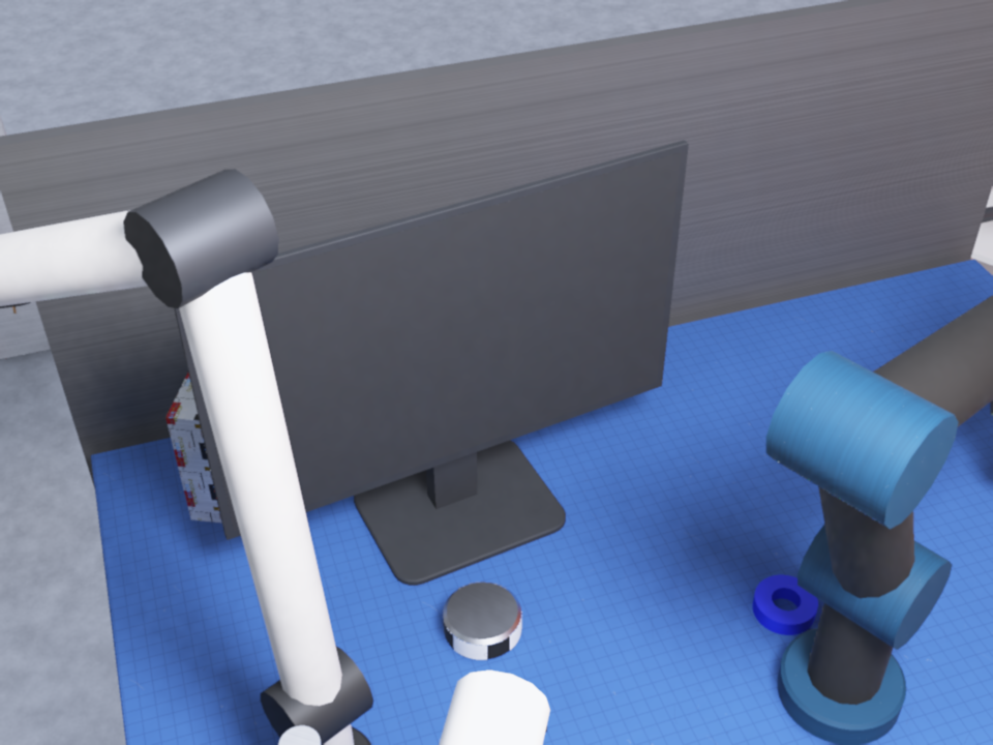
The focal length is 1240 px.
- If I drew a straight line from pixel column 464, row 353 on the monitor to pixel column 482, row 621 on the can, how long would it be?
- 0.29 m
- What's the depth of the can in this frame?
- 1.32 m
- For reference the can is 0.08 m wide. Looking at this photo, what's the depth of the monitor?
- 1.3 m
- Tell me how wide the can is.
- 0.08 m
